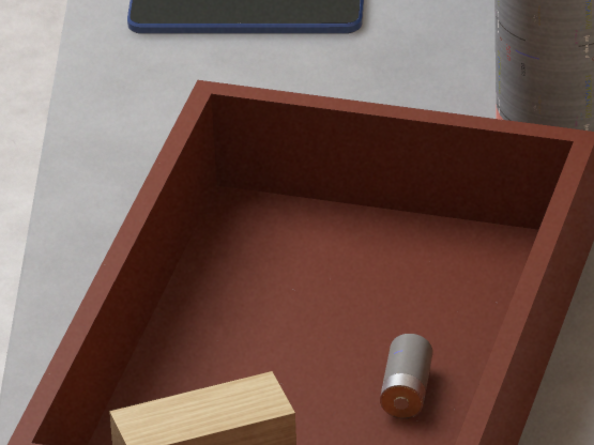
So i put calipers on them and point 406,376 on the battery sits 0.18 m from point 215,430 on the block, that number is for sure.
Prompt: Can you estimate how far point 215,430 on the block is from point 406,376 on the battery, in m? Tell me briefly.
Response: The answer is 0.18 m.

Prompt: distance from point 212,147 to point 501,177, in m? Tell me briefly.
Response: Straight line: 0.24 m.

